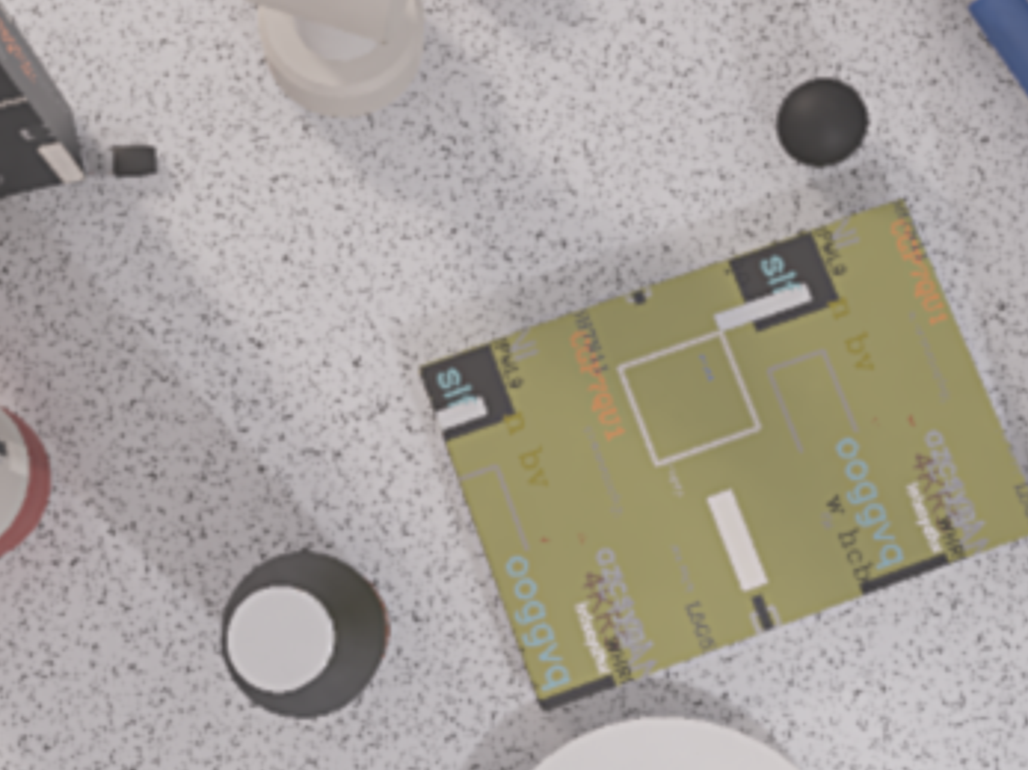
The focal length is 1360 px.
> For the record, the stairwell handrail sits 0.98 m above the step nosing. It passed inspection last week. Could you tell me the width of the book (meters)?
Around 0.165 m across.
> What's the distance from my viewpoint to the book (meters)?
The depth is 0.625 m.
